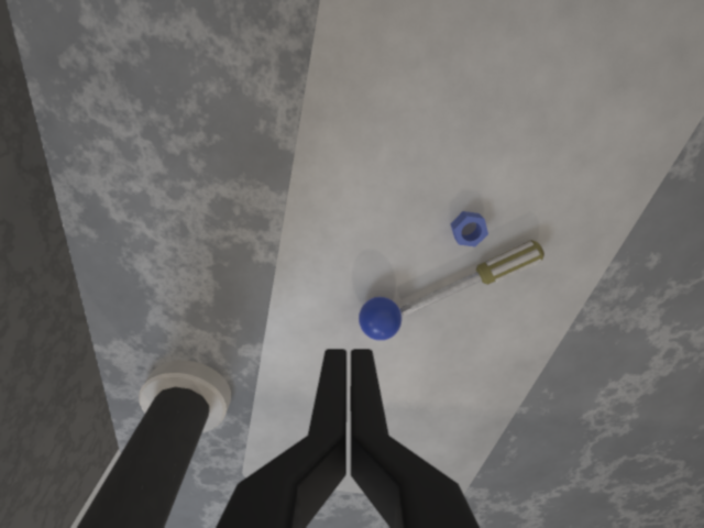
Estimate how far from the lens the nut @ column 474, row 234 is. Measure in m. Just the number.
0.309
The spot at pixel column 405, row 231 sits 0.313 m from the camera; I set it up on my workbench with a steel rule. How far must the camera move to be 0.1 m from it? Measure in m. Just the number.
0.213
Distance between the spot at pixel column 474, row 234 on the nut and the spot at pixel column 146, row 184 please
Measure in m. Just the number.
0.275
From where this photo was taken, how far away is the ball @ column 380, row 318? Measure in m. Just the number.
0.311
